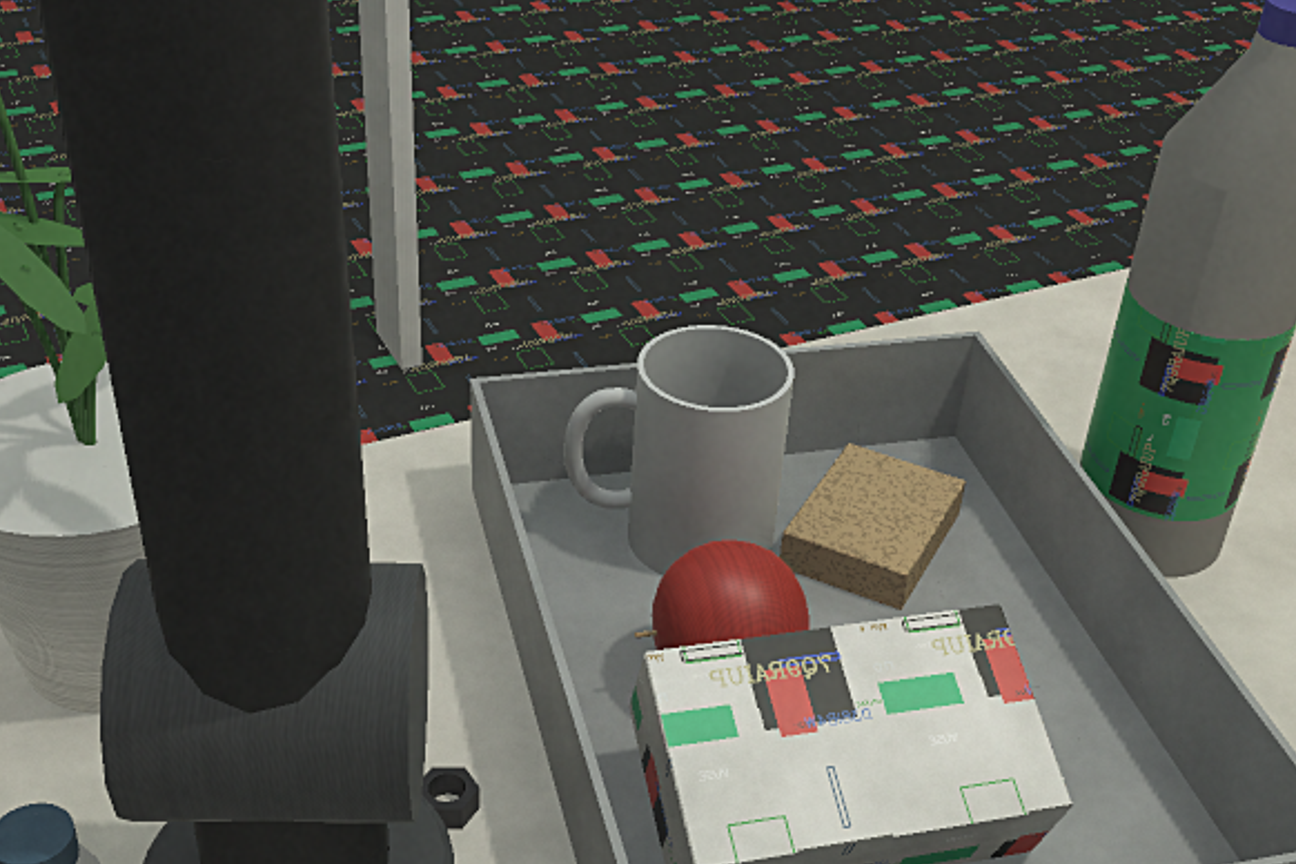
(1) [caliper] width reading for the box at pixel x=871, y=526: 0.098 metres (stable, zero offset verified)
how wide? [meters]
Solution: 0.098 metres wide.
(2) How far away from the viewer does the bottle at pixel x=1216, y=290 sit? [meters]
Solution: It's 1.058 metres away.
